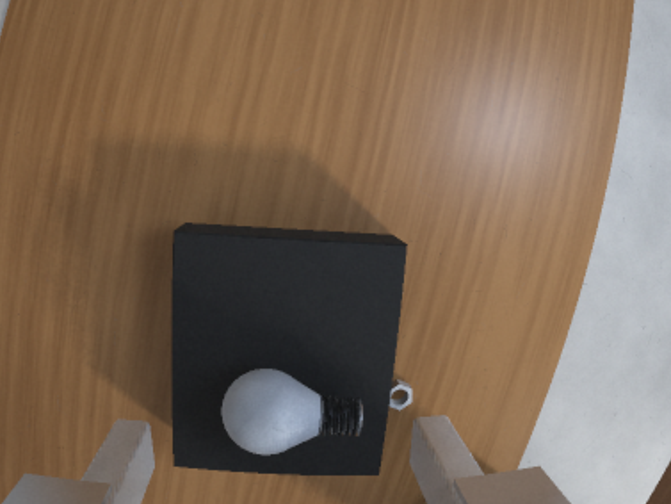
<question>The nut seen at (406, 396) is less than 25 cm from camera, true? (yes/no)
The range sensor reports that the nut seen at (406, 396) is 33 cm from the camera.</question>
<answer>No</answer>
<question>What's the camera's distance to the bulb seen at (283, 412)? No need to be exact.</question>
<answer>That's 24 cm.</answer>
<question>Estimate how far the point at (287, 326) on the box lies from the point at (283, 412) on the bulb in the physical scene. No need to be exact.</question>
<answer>It comes to 5 cm.</answer>
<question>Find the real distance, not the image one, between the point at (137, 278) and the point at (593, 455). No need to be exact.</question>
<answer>It comes to 36 cm.</answer>
